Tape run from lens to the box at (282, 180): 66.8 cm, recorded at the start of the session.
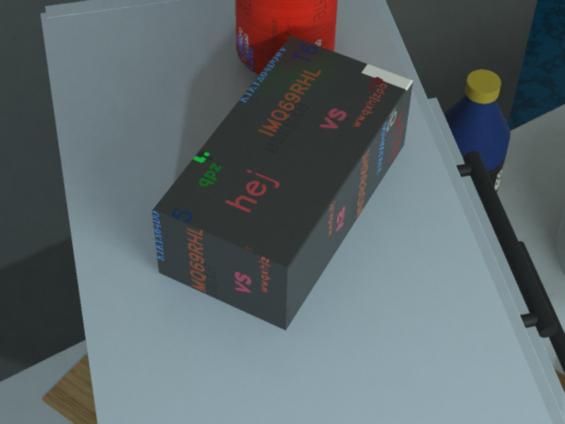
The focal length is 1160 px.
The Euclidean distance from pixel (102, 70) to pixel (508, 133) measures 56.1 cm.
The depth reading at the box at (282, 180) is 66.8 cm.
